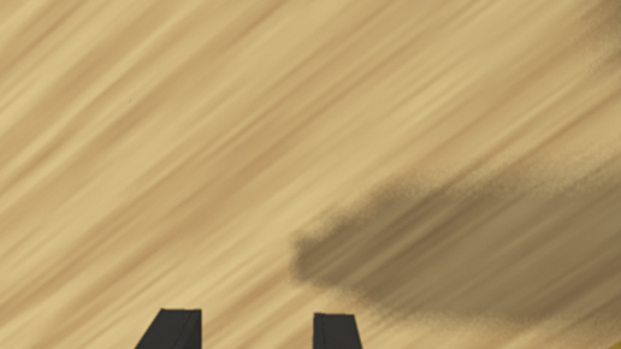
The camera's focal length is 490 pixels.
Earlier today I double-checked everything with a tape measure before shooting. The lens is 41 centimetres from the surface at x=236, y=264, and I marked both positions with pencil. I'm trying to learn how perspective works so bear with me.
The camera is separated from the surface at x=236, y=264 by 41 centimetres.
